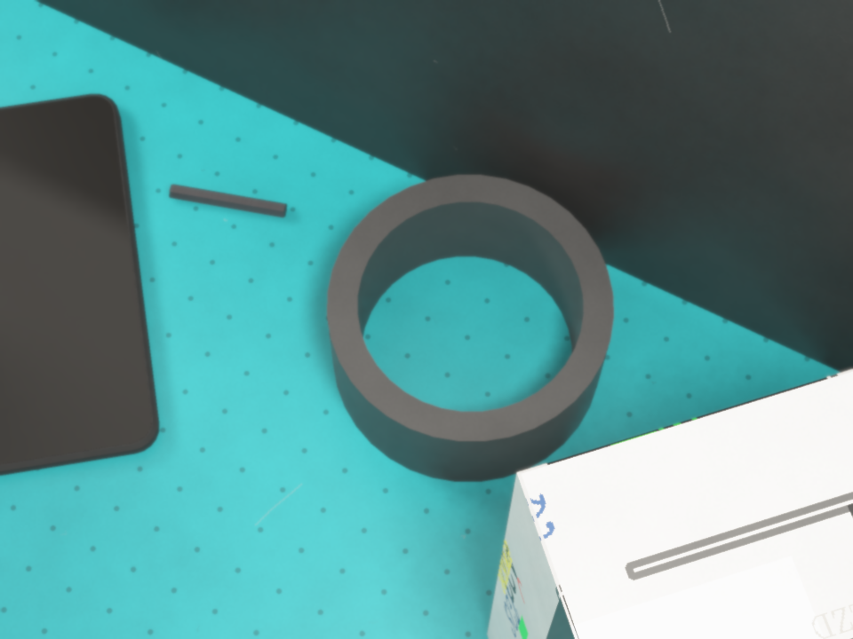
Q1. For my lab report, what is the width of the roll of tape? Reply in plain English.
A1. Roughly 3.7 inches.

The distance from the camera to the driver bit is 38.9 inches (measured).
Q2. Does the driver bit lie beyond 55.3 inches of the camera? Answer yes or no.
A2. No

